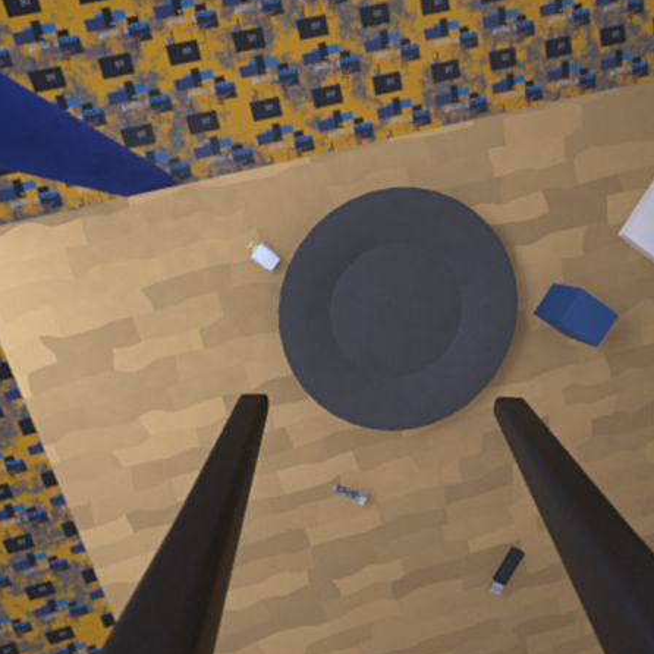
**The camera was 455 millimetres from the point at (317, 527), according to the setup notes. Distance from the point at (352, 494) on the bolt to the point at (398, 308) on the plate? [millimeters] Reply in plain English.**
Straight line: 177 millimetres.

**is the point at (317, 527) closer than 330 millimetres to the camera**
nope

